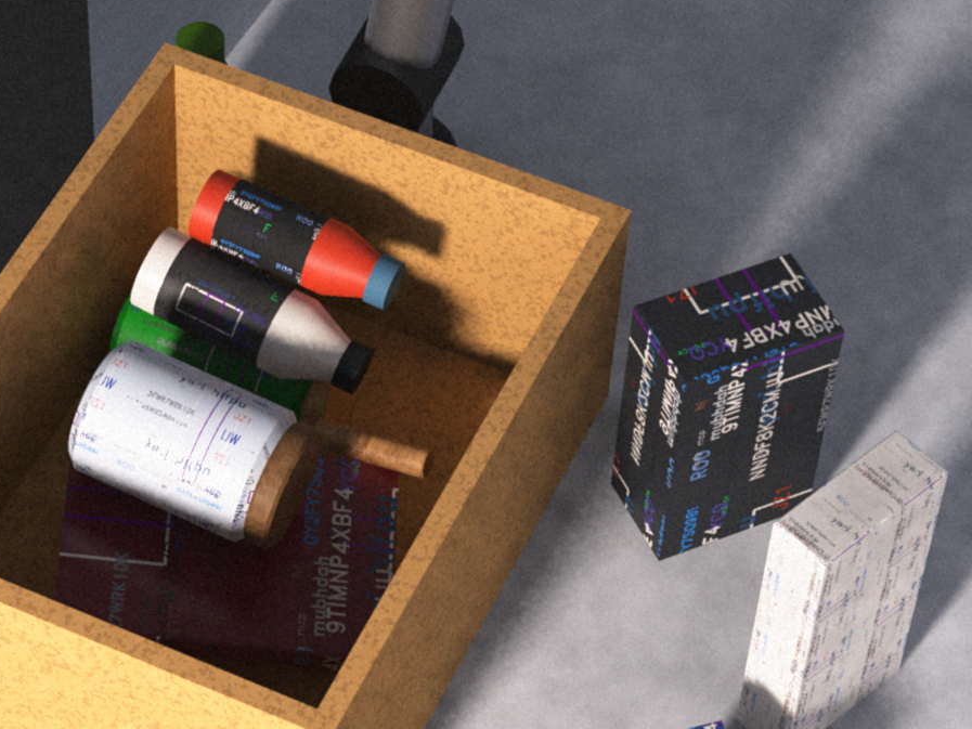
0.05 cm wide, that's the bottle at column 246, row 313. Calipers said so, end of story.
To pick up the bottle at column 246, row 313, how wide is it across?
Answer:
That 0.05 cm doesn't fit this picture. I'd estimate 0.05 m.
